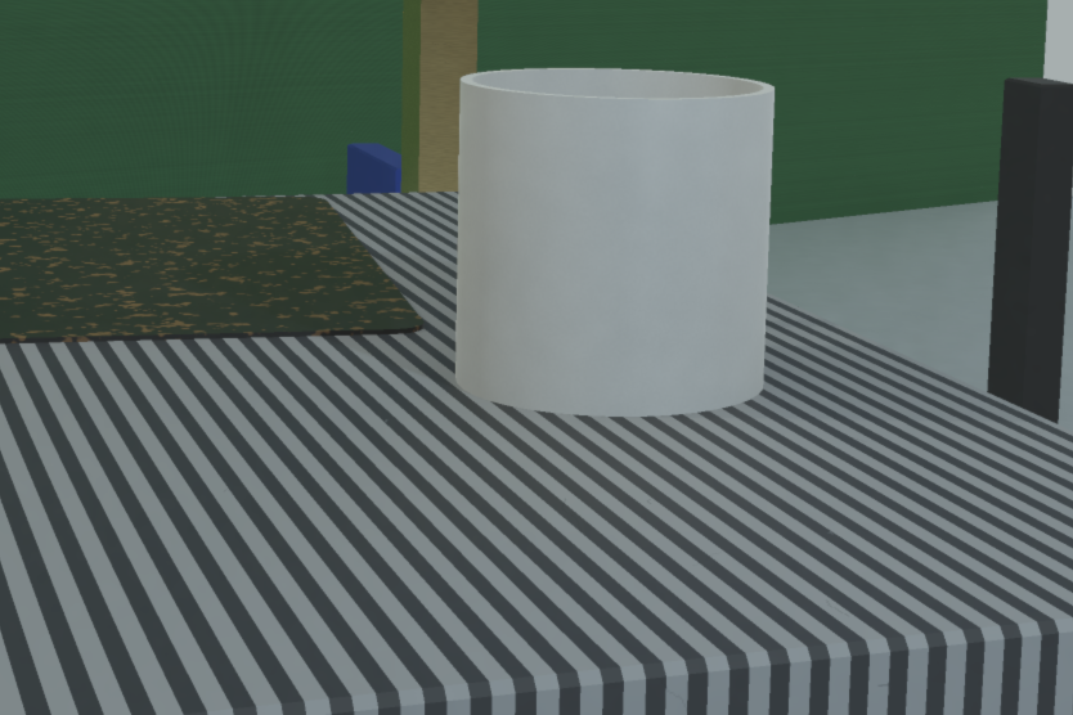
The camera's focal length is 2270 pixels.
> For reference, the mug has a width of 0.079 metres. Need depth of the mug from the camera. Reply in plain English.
The mug sits 0.558 metres from the camera.
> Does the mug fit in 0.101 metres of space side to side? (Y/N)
Y
